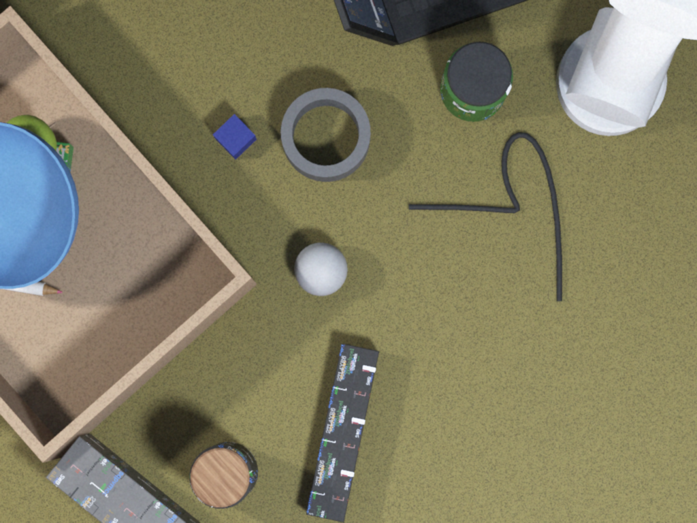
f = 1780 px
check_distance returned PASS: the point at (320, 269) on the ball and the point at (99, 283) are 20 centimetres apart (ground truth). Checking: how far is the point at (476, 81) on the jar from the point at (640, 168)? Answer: I get 18 centimetres.
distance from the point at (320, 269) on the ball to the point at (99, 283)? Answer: 20 centimetres, going by the figure you gave.
